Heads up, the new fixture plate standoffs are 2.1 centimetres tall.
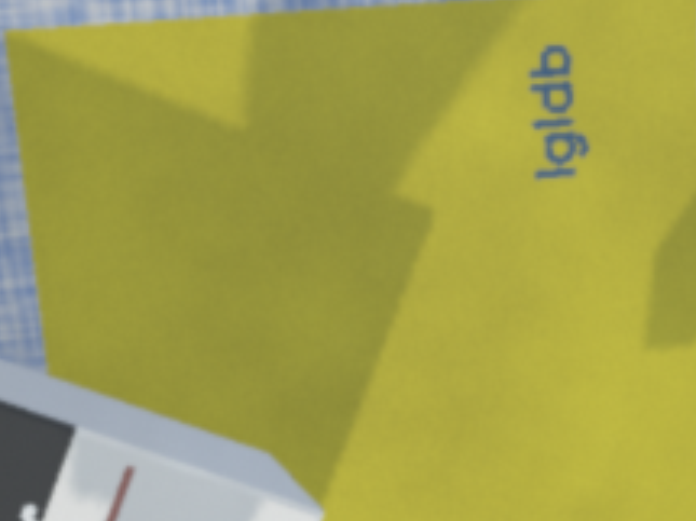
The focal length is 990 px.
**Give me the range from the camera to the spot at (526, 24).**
17 centimetres.

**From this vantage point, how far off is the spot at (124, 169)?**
15.3 centimetres.

